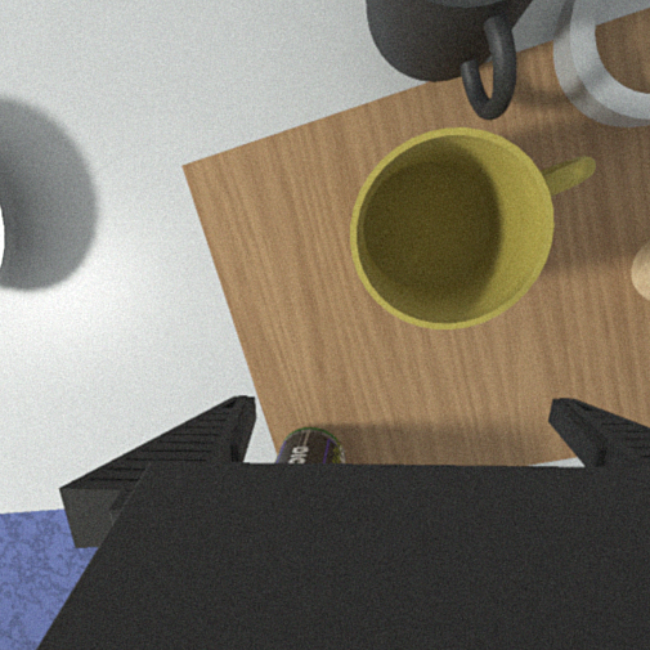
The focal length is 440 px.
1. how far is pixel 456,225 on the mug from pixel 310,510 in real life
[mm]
about 262 millimetres
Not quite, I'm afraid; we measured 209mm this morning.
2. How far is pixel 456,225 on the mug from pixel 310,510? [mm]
209 millimetres
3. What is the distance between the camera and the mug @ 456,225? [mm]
about 236 millimetres
